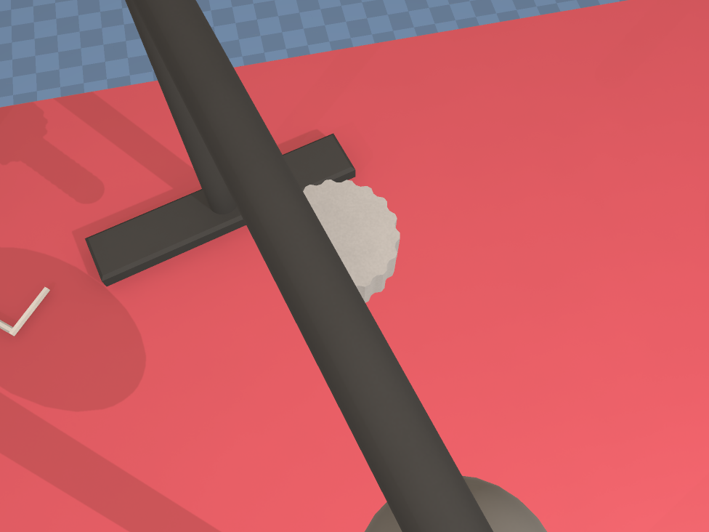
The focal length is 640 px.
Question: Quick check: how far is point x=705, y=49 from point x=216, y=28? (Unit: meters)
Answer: Estimated: 1.272 m.

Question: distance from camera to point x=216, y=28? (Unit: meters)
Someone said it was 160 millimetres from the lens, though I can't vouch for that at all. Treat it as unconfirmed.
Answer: Around 1.509 m.

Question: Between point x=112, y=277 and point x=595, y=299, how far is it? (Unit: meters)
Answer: About 0.275 m, straight-line.

